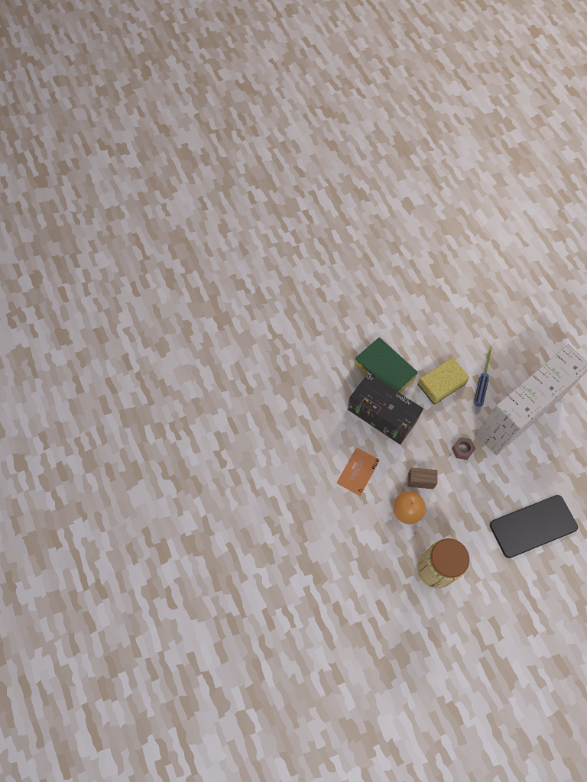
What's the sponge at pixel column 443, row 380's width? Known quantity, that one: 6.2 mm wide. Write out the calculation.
6.2 mm can't be right, so I'll go by the picture.
Depth ≈ 142.5 cm
Edge pixels: (434, 368), (451, 392)
Apparent size = √((451 - 434)² + (392 - 368)²) = 29 px
Focal length ≈ 690 px
True size = depth × apparent size / focal length = 142.5 × 29 / 690 = 6.0 cm
